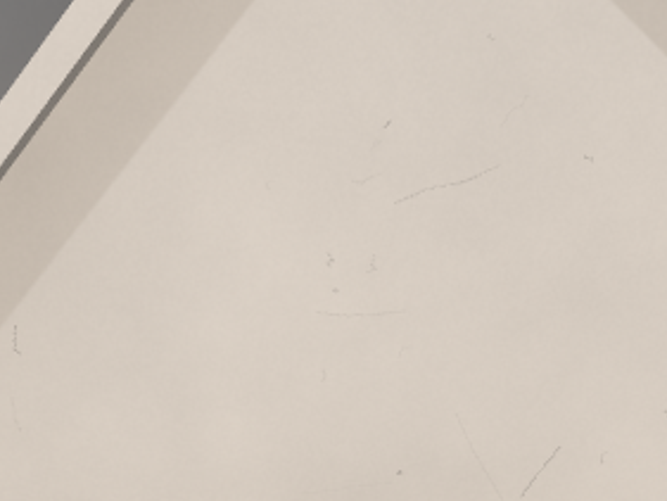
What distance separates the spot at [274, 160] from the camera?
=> 164 mm
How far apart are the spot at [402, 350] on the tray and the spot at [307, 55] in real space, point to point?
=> 54 mm
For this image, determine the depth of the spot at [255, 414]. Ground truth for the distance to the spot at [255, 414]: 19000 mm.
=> 19000 mm can't be right. It looks like about 175 mm.
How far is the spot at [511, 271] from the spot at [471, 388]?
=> 22 mm
